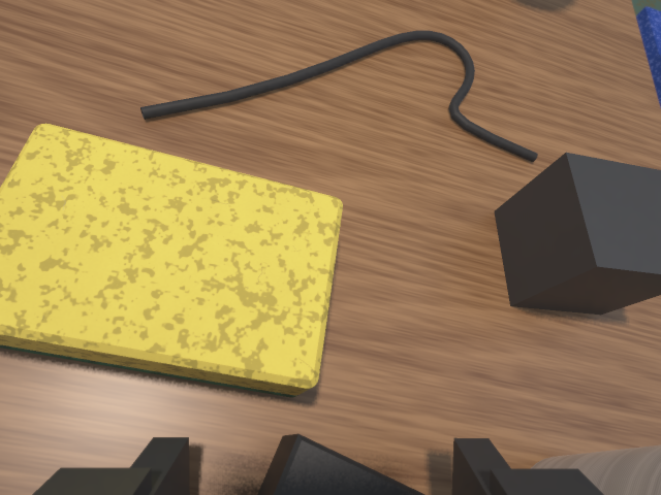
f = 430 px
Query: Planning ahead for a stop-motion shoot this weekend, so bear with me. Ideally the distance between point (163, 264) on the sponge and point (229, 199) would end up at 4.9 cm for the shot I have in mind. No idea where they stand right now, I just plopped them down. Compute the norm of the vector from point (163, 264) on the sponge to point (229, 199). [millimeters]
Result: 29
